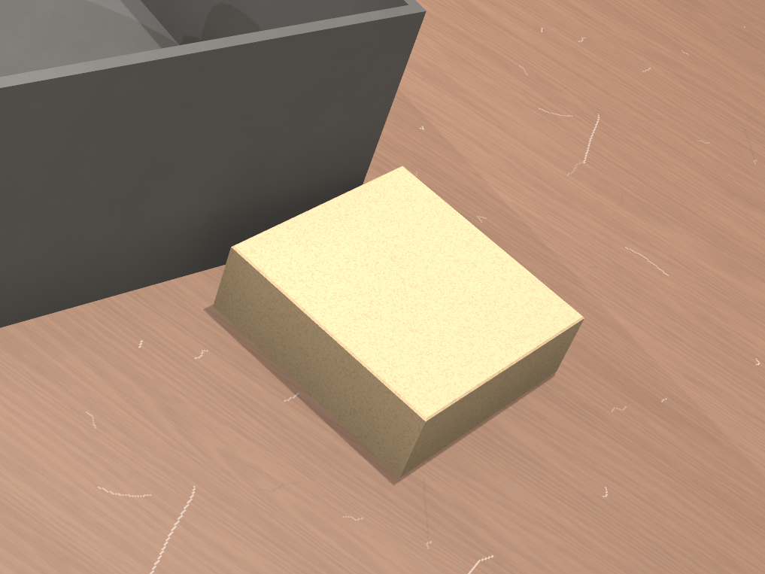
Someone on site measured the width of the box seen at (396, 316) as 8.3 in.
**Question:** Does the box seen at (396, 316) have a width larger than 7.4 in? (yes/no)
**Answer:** Yes.

